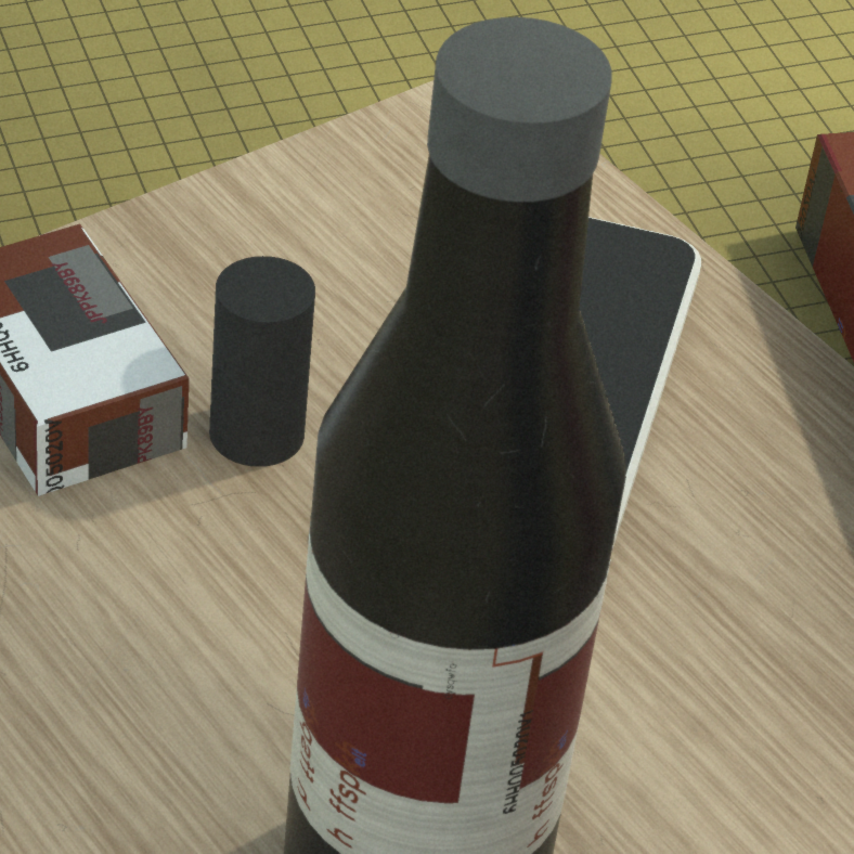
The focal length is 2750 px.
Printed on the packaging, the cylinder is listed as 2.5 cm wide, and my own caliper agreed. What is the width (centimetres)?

2.5 cm

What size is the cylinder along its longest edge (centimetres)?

~5.7 cm

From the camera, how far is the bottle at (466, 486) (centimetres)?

~51 cm

